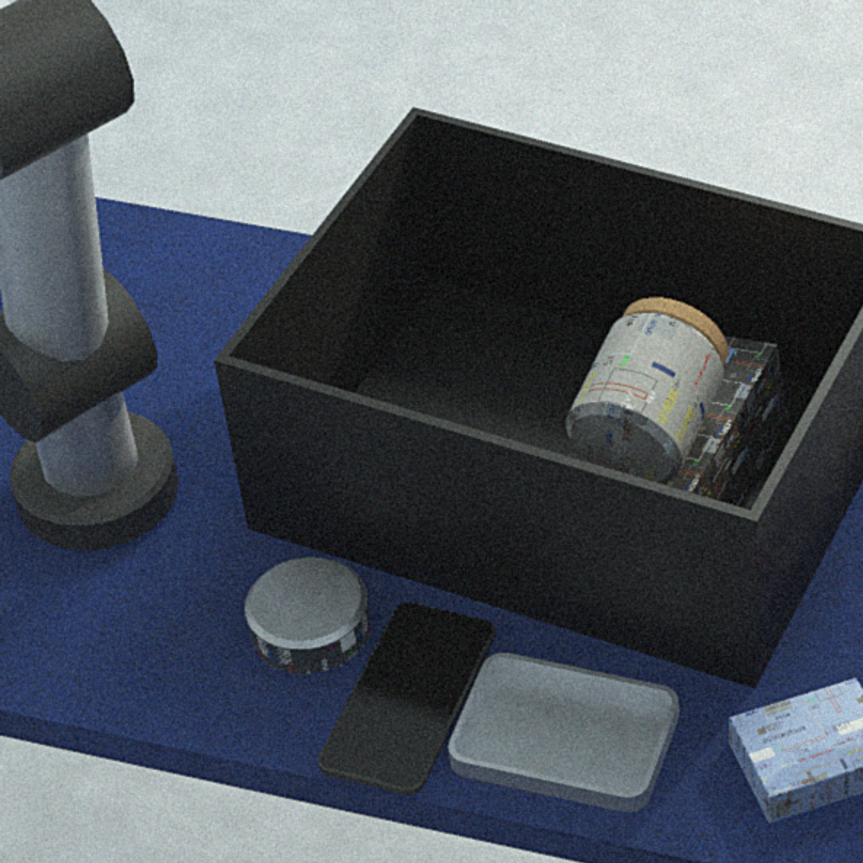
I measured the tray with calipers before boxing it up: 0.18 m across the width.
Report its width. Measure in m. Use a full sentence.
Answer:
The true width of the tray is 0.18 metres.
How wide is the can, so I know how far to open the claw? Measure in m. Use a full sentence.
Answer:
The span of the can from edge to edge is 0.1 metres.
